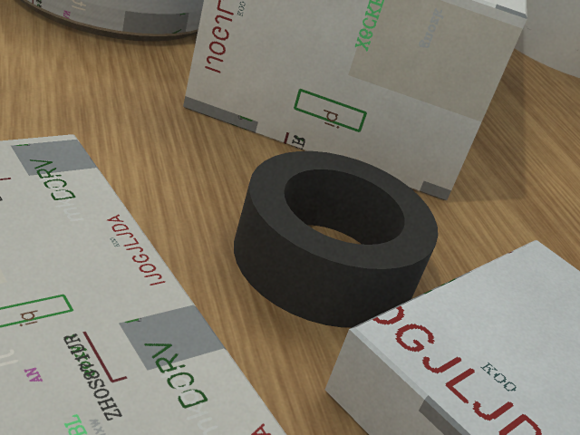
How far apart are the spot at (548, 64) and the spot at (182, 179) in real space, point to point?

~0.233 m.

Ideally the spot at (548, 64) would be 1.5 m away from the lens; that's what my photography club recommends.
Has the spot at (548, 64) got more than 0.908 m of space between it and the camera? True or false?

False.

